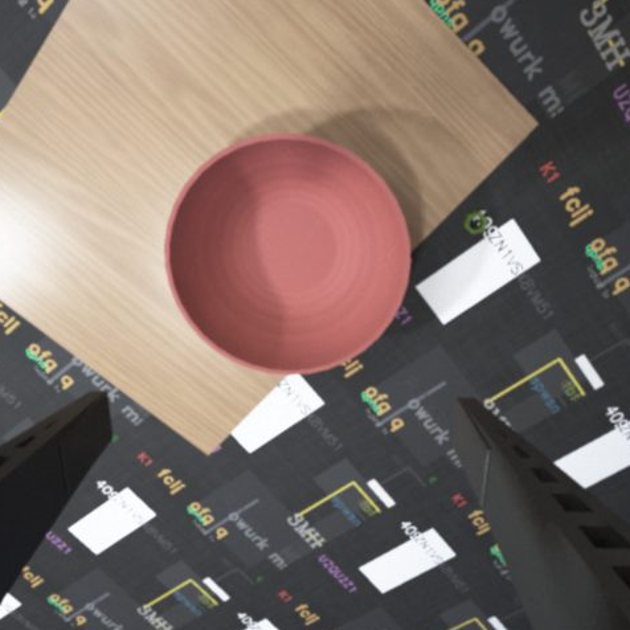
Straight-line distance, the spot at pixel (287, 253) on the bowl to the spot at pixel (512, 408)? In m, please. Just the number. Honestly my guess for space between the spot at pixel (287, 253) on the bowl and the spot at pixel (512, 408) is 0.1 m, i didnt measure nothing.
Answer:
0.2
